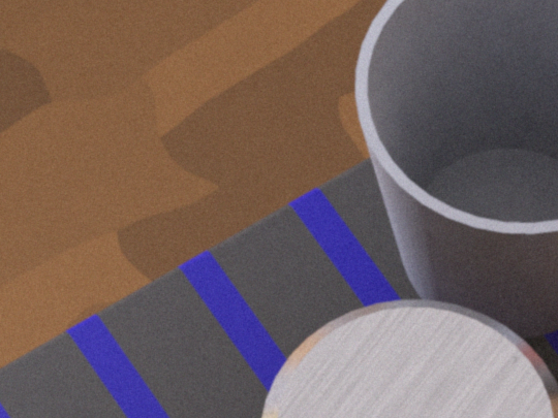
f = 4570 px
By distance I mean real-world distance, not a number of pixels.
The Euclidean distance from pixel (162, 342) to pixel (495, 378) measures 15 cm.
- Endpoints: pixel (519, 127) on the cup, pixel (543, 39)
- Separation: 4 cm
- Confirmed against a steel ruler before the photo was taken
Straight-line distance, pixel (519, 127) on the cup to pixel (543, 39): 4 cm.
